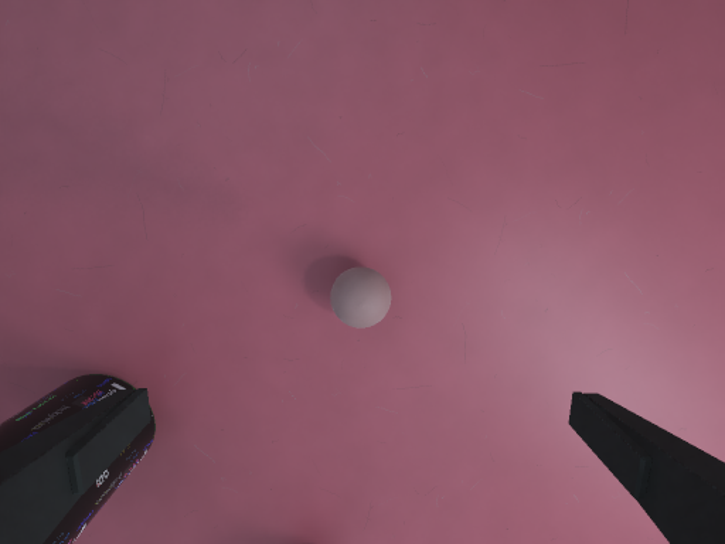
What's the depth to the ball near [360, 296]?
7.8 inches
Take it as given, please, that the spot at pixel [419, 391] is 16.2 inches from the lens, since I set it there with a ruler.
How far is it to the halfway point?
8.1 inches
